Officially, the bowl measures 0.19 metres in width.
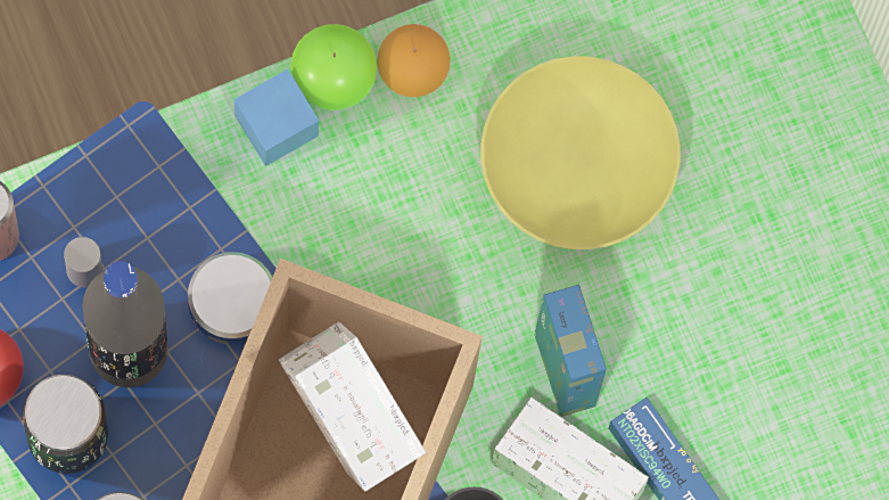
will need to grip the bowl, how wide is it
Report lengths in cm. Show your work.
Physical span = 19.0 cm (your figure)
Answer: 19.0 cm
